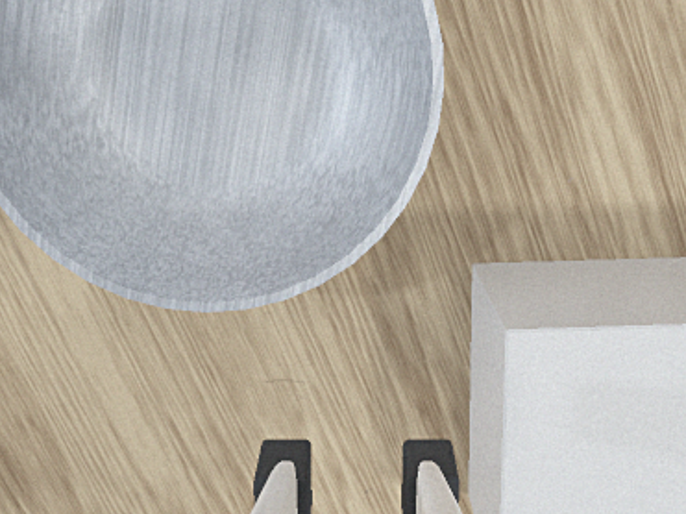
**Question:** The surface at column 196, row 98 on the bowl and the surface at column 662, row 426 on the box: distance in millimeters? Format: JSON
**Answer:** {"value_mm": 167}

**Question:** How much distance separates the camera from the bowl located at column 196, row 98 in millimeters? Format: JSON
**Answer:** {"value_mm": 276}

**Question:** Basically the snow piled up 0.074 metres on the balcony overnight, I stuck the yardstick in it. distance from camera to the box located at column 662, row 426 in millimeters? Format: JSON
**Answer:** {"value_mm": 243}

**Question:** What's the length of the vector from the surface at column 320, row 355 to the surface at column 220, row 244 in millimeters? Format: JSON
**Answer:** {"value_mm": 55}

